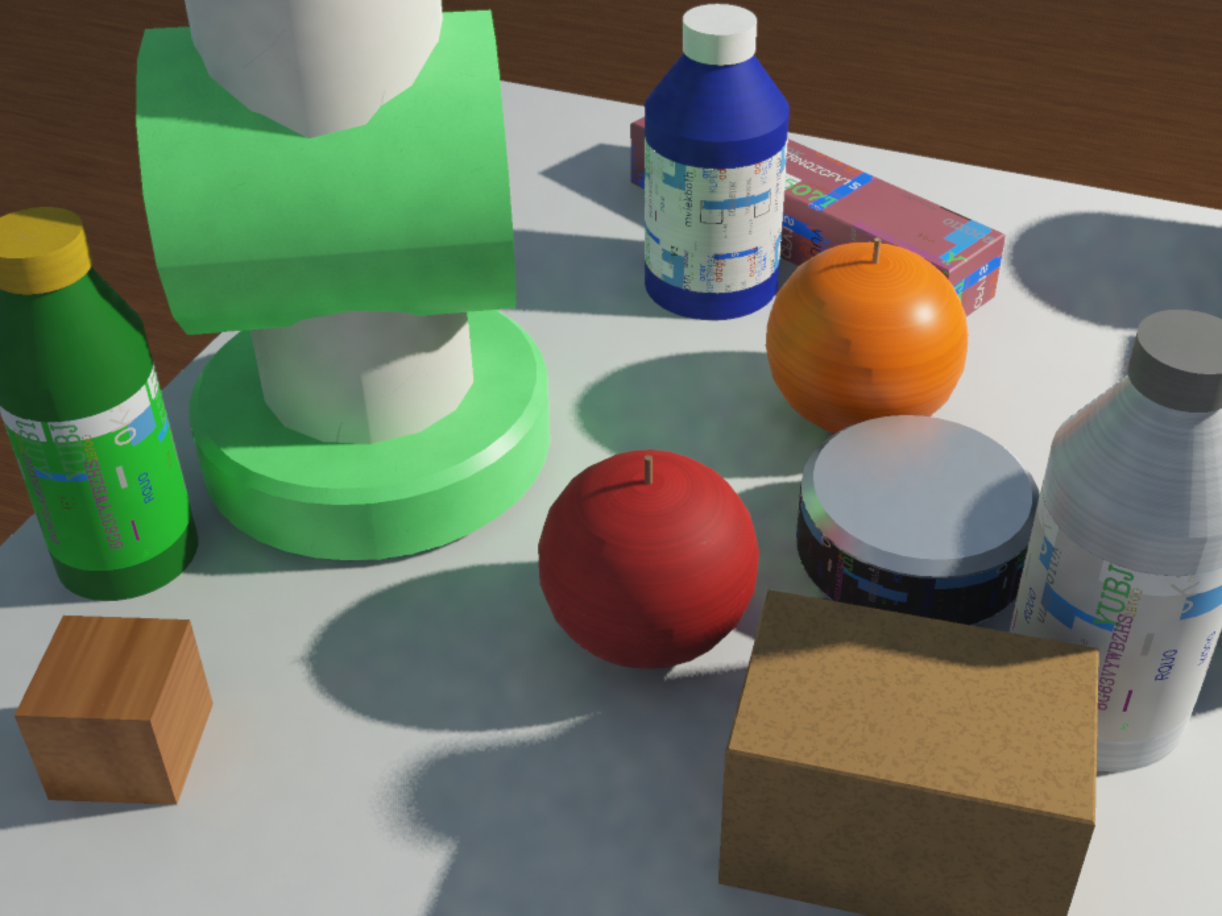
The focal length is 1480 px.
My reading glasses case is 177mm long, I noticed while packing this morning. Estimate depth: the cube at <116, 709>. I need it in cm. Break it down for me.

Physical size ≈ 6.0 cm
Edge pixels: (19, 706), (209, 713)
Size in the image = √((209 - 19)² + (713 - 706)²) = 190 px
Depth = focal length · physical size / size in the image = 1480 · 6.0 / 190 = 46.7 cm
